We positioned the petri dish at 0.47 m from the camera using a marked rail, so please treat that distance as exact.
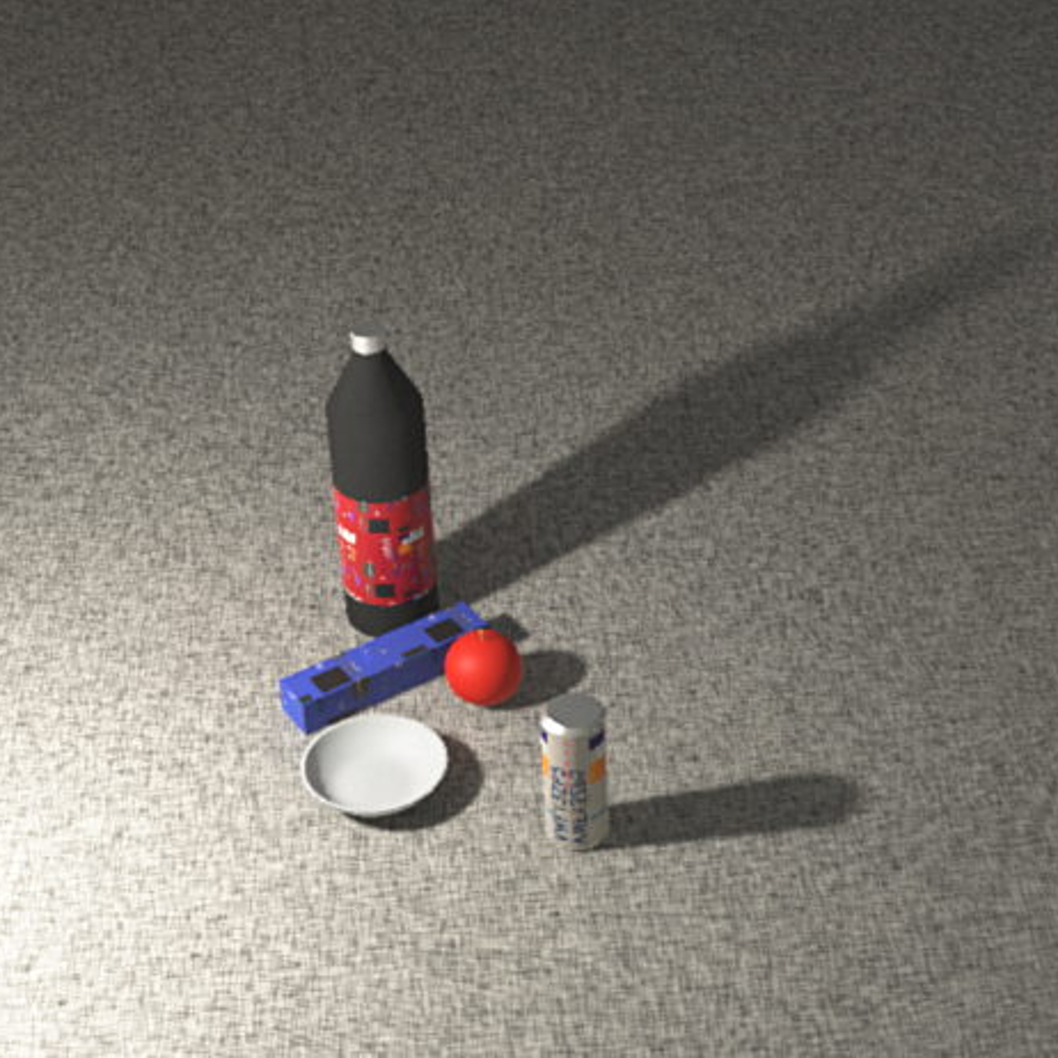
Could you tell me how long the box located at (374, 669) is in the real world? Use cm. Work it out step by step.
Distance ≈ 219.5 cm
Endpoints: (284, 711), (485, 622)
Size in the image = √((485 − 284)² + (711 − 622)²) = 220 px
Focal length ≈ 2430 px
Physical size = distance × size in the image / focal length = 219.5 × 220 / 2430 = 19.9 cm
